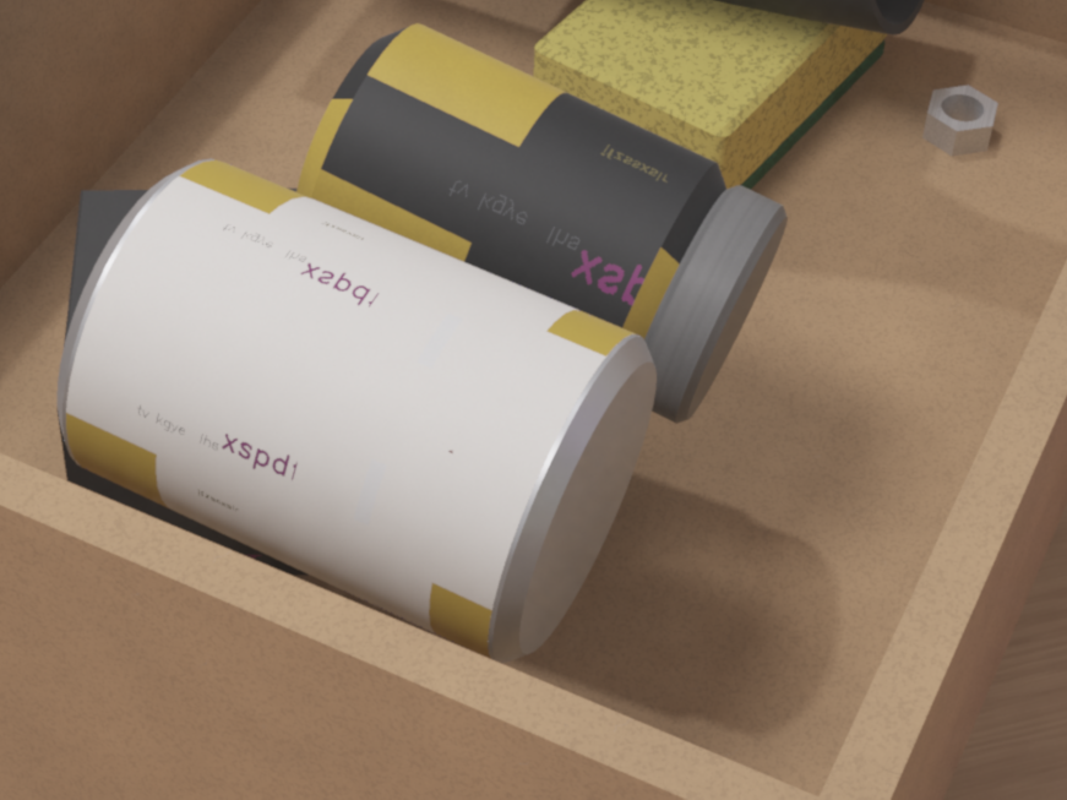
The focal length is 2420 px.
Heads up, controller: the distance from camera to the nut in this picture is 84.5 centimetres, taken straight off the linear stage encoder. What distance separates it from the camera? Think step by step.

Depth = 84.5 cm, as given
There's nothing to calculate: the depth is 84.5 cm.
